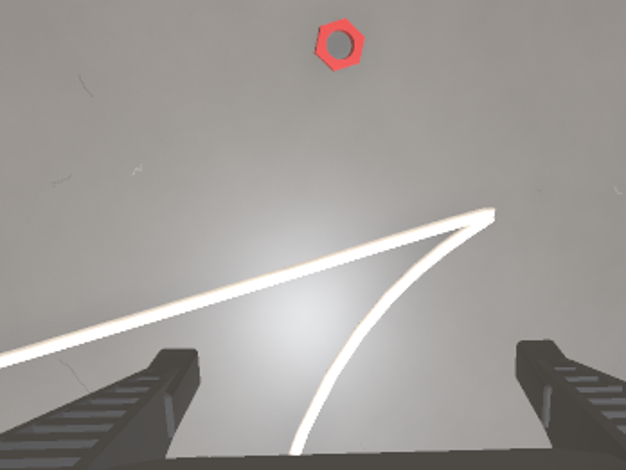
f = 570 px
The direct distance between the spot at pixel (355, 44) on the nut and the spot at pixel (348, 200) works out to 7.2cm.
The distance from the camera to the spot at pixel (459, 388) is 30.5cm.
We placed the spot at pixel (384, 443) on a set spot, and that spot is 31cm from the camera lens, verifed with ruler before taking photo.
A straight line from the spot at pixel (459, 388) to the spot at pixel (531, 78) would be 16.4cm long.
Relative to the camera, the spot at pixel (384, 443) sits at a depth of 31cm.
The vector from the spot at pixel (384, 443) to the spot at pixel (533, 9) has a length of 23.2cm.
